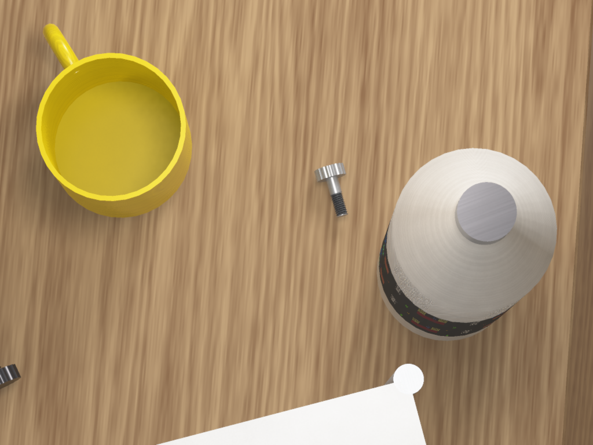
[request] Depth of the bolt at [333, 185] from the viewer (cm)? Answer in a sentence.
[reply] The distance between the lens and the bolt at [333, 185] is 145 centimeters.
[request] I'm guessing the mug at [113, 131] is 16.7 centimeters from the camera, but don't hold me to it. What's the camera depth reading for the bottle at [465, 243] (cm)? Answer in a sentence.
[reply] Along the camera's viewing axis, the bottle at [465, 243] is 117.3 centimeters out.
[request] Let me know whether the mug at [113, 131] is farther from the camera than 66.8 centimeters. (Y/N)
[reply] Y.
